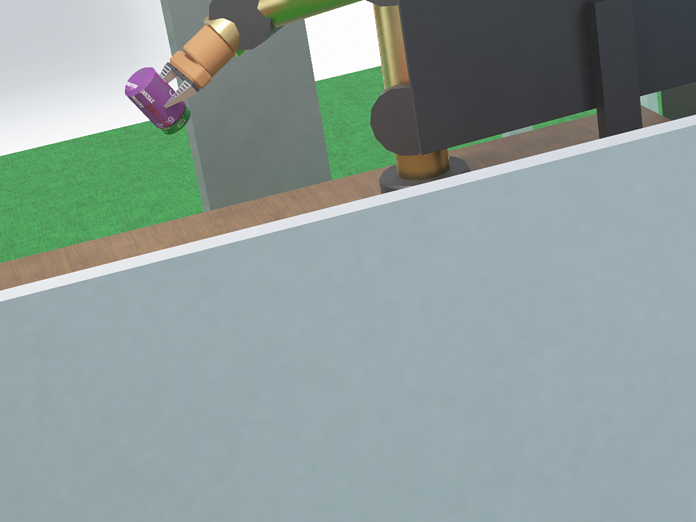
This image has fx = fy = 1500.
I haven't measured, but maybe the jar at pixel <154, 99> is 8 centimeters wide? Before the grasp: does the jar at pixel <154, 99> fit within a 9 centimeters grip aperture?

yes

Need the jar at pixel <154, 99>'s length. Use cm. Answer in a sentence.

Along its longest axis, the jar at pixel <154, 99> measures 11 centimeters.

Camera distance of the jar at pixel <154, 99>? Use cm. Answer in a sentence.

In camera coordinates, the jar at pixel <154, 99> has a depth of 233 centimeters.

